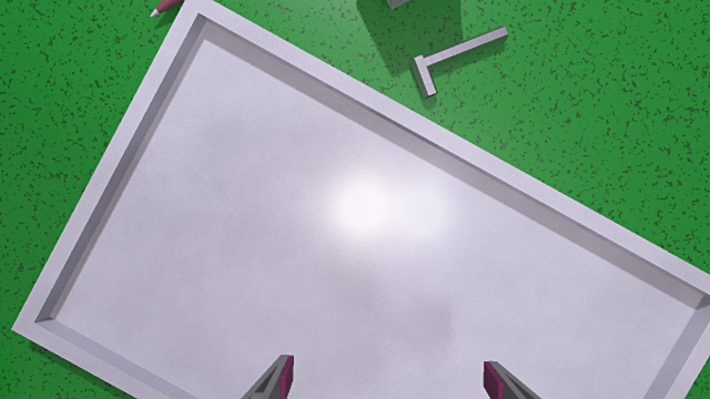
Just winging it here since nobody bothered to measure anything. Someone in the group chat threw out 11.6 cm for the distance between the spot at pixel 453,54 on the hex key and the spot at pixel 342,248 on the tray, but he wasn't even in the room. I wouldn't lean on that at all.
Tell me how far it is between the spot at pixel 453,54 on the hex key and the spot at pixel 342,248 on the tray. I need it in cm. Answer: 9.2 cm
